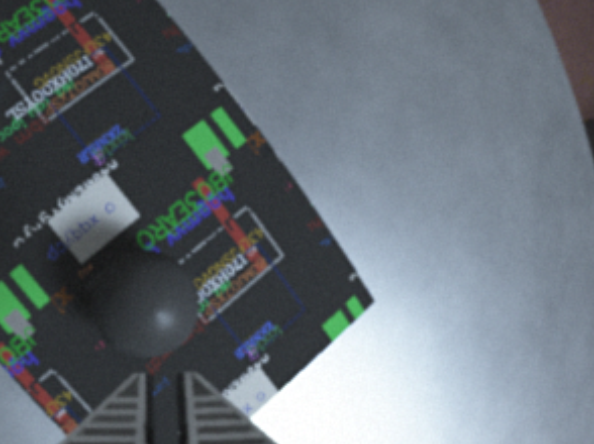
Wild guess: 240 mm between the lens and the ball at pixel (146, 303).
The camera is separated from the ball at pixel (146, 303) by 180 mm.
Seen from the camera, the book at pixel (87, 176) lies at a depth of 212 mm.
